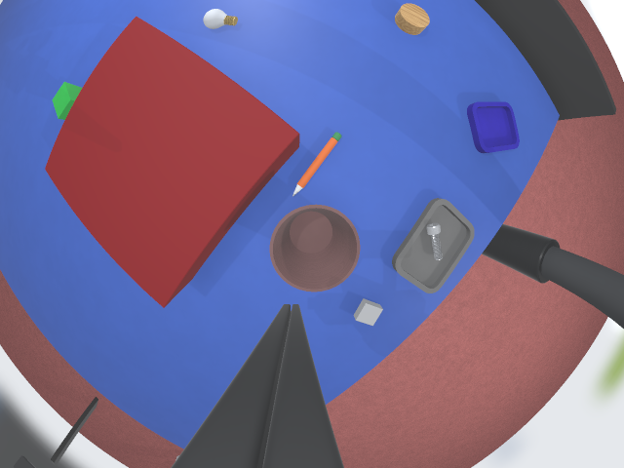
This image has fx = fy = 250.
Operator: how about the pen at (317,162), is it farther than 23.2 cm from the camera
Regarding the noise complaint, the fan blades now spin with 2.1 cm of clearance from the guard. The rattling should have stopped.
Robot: yes
